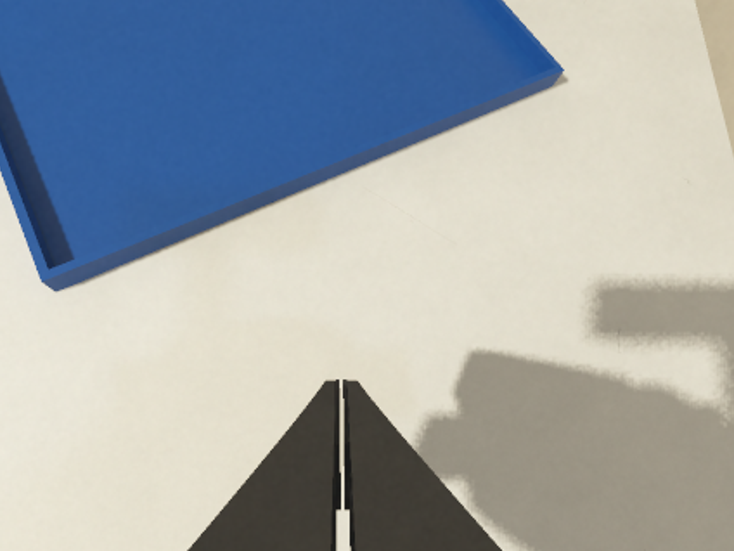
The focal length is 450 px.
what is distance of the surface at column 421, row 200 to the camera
20.6 centimetres
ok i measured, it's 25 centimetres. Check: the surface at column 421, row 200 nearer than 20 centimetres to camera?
no
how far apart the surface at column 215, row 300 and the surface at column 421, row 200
12.2 centimetres
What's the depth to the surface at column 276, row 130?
24.6 centimetres
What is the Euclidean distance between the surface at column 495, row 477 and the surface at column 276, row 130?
20.5 centimetres
